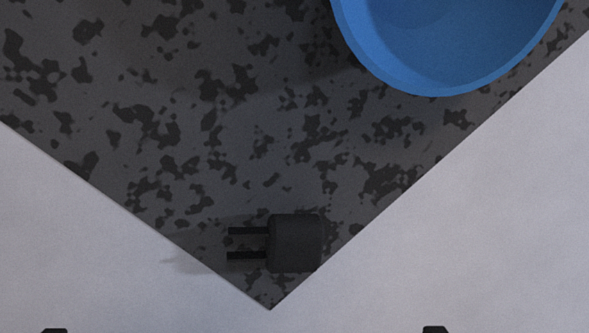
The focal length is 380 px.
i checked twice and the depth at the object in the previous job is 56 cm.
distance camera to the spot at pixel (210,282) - 18 cm.
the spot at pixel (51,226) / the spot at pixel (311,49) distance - 13 cm.
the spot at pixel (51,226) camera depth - 16 cm.
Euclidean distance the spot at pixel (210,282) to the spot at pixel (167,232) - 3 cm.
